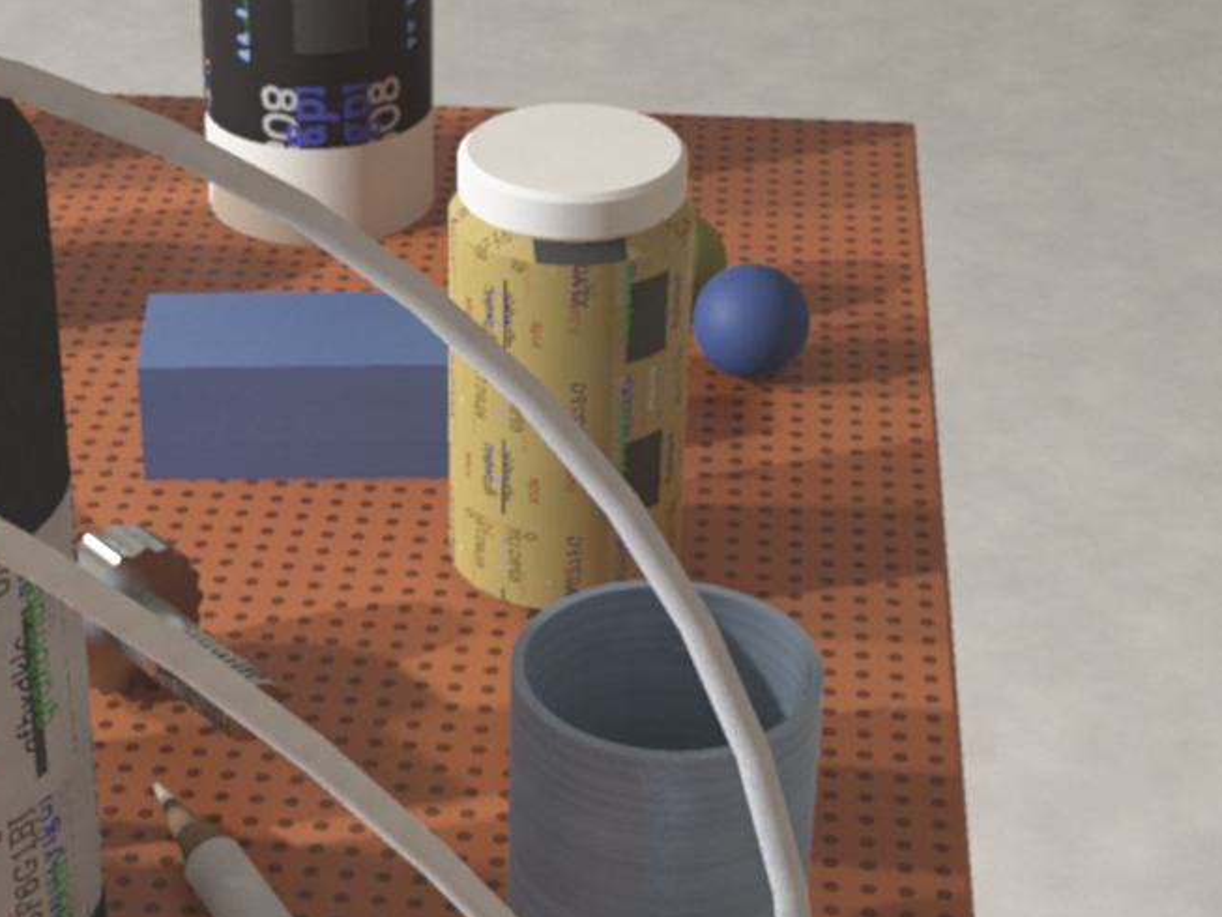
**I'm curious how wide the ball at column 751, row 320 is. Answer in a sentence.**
The width of the ball at column 751, row 320 is 3.8 cm.

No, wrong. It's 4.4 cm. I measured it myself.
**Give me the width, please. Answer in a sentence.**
The span of the ball at column 751, row 320 from edge to edge is 4.4 cm.

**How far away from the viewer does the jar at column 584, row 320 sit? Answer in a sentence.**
The distance between the lens and the jar at column 584, row 320 is 92.2 cm.

